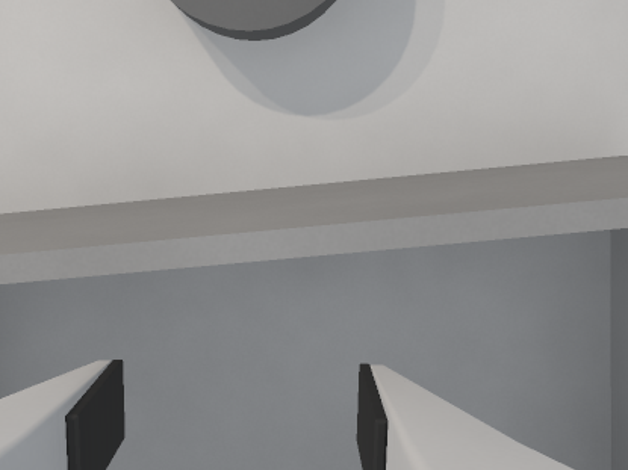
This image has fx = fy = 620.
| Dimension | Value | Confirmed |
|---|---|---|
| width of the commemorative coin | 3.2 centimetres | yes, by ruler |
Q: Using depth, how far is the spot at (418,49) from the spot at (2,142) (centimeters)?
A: 12.8 centimetres
